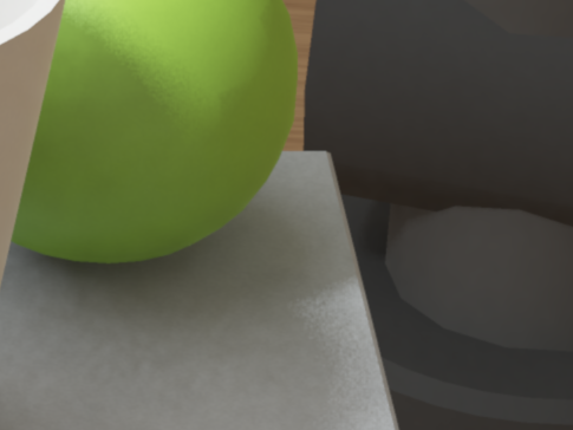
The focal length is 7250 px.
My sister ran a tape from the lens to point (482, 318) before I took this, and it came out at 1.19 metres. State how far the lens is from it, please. 1.19 metres
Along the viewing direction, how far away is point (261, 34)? 0.92 metres
